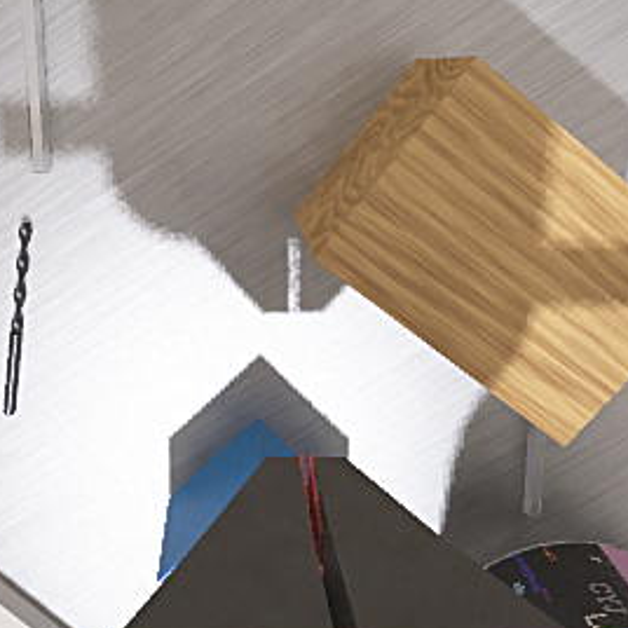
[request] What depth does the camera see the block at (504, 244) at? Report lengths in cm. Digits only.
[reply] 13.7
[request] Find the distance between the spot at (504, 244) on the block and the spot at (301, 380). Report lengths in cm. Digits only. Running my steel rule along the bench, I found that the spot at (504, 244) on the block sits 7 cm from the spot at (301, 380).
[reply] 7
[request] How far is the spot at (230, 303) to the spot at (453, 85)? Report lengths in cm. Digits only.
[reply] 7.8
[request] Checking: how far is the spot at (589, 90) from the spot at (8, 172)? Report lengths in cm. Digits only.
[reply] 13.4
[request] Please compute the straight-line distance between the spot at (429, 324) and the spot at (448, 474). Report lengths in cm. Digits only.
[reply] 7.4
